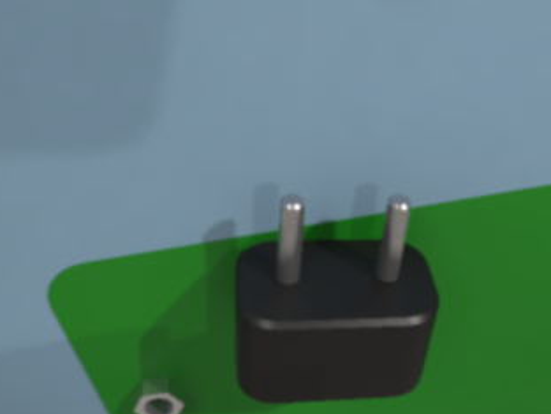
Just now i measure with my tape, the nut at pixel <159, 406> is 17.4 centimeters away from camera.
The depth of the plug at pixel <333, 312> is 13.1 centimeters.
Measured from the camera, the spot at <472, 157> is 13.8 centimeters away.
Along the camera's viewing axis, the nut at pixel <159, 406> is 17.4 centimeters out.
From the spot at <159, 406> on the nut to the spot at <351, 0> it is 10.5 centimeters.
